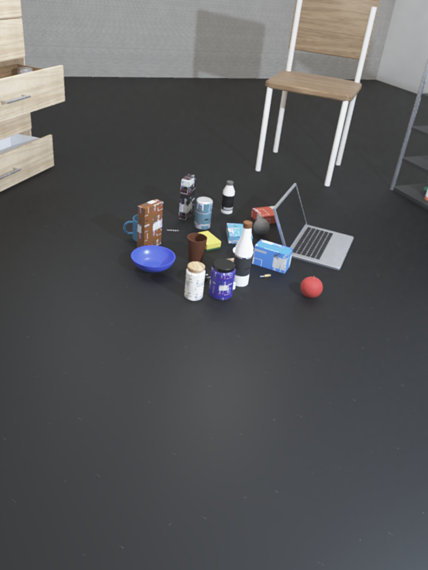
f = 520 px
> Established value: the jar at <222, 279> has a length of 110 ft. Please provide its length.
It looks closer to 0.4 ft, so I'd double-check that 110 ft.
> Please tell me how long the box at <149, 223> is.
~0.5 ft.
